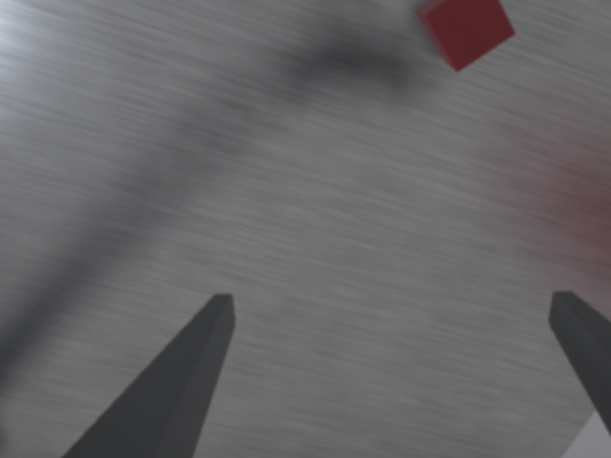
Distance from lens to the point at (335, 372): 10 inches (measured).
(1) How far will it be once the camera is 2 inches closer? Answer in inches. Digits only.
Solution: 8
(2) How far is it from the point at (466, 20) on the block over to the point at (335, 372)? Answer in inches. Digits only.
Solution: 7
